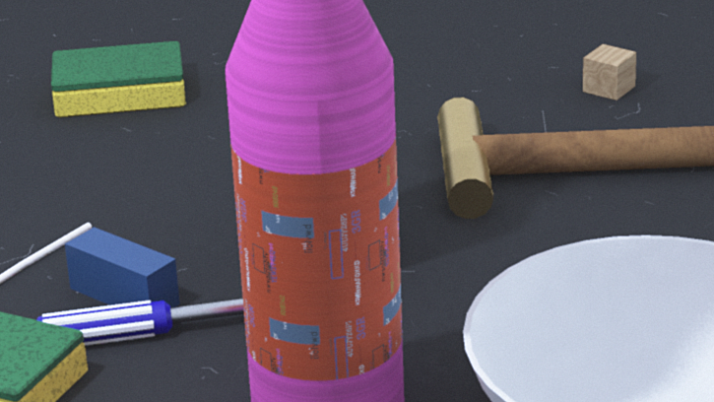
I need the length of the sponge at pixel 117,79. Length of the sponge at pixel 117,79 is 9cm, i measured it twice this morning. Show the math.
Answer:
Actual size = 9.0 cm (as stated)
Answer: 9.0 cm
